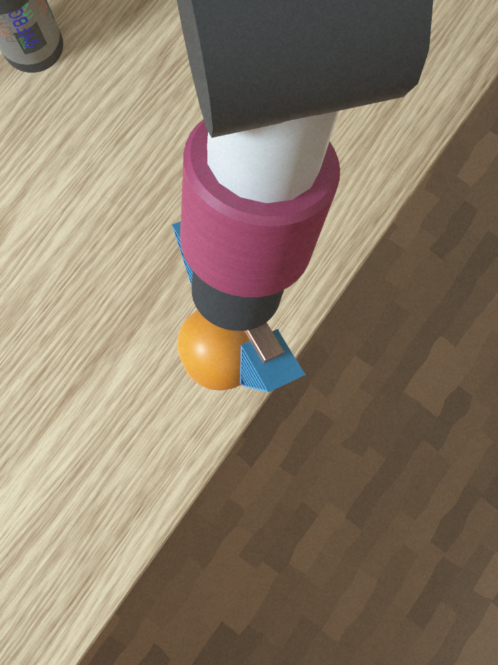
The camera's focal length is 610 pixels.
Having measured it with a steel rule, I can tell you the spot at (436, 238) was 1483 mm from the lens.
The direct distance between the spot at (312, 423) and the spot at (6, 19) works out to 1076 mm.
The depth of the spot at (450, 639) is 1363 mm.
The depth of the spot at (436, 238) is 1483 mm.
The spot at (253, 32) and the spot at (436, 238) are 1392 mm apart.
